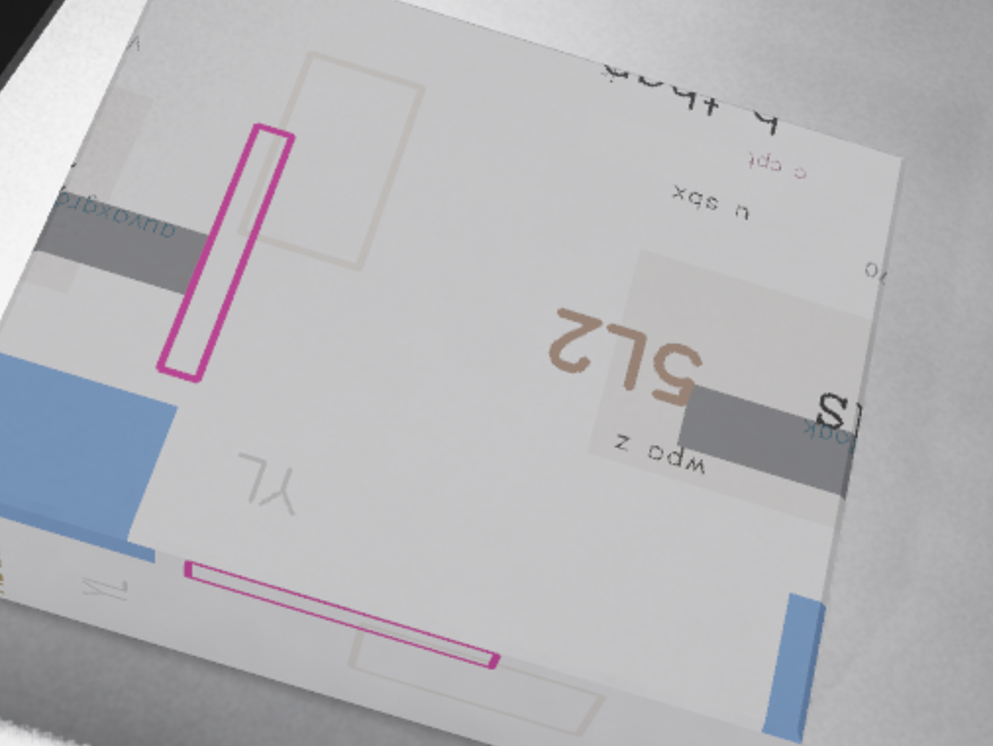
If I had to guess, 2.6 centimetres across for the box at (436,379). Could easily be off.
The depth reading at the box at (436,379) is 19.7 centimetres.
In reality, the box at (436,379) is 8.2 centimetres wide.
